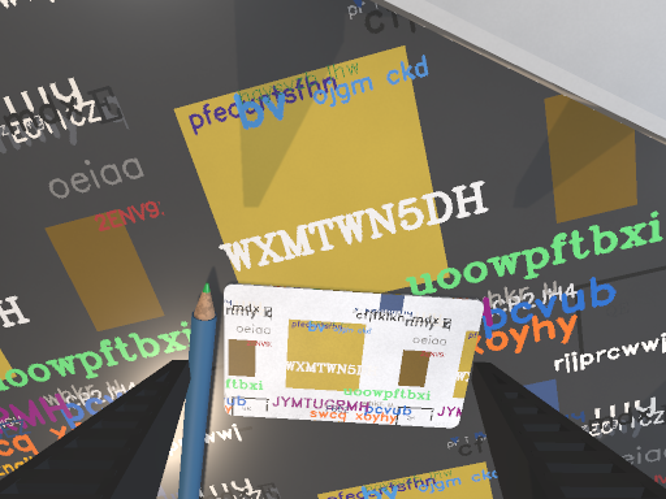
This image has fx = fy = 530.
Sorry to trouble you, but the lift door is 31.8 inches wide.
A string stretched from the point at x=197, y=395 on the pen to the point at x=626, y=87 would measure 6.4 inches.
